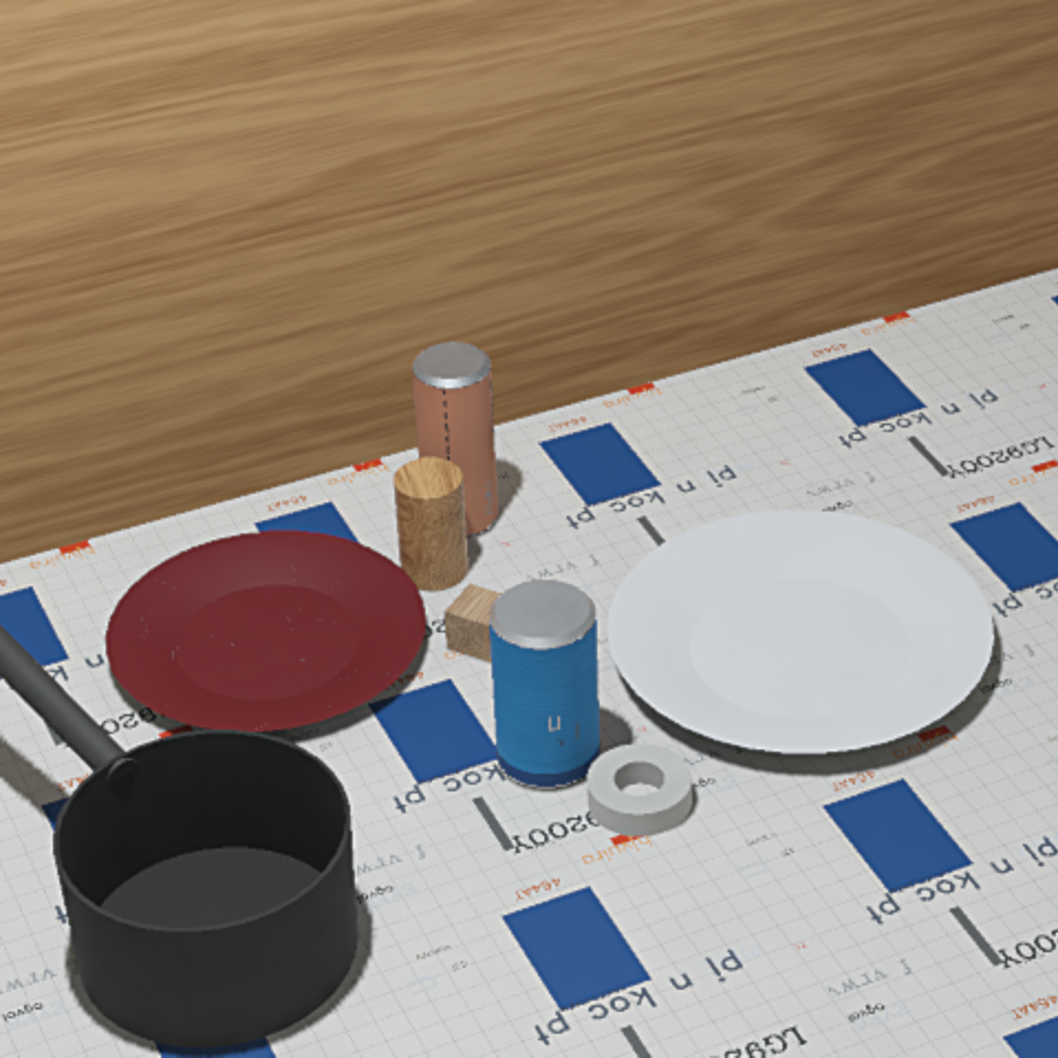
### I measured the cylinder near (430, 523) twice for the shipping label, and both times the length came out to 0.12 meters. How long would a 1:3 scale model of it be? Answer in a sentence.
That comes to 0.04 meters.

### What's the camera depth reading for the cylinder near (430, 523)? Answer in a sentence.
In camera coordinates, the cylinder near (430, 523) has a depth of 2.67 meters.

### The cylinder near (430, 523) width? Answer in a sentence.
The width of the cylinder near (430, 523) is 0.06 meters.

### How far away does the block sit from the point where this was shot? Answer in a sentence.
The block has a depth from the camera of 2.62 meters.

